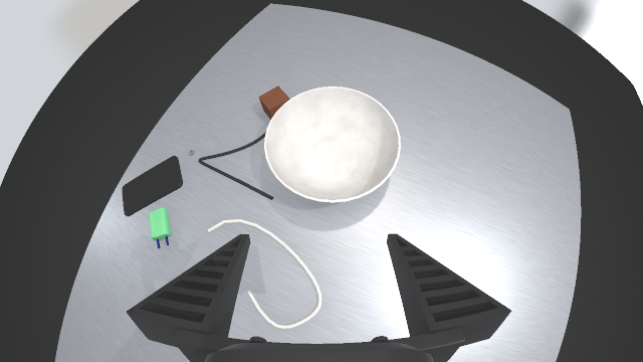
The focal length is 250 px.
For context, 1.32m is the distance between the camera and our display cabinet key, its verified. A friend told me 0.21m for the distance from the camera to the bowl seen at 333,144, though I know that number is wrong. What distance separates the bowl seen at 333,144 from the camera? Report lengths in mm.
404
